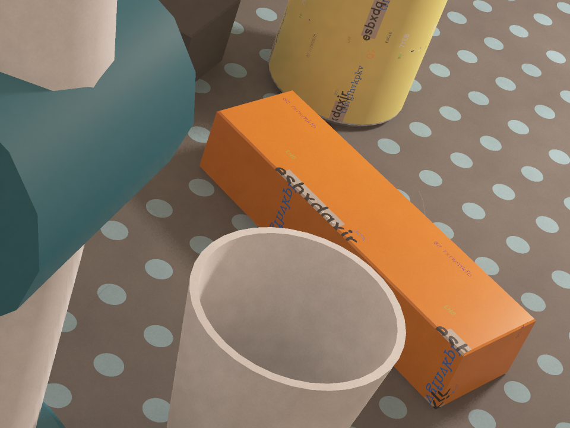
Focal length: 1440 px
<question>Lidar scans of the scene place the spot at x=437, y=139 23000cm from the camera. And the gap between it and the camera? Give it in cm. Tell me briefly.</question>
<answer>That 23000cm doesn't fit this picture. I'd estimate 74.5cm.</answer>
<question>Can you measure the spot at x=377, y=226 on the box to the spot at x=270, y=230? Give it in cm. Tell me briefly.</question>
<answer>Somewhere around 12cm.</answer>
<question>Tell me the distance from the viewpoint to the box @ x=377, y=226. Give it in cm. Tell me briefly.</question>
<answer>Roughly 62.2cm.</answer>
